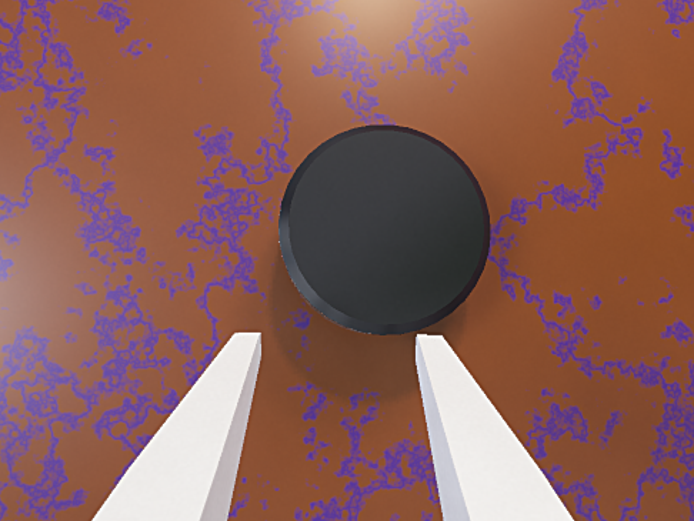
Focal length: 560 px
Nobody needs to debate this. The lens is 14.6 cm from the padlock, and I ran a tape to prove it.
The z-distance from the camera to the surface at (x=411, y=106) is 26.2 cm.
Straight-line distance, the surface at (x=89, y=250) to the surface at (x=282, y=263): 8.3 cm.
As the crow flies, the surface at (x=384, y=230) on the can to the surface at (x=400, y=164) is 2.7 cm.
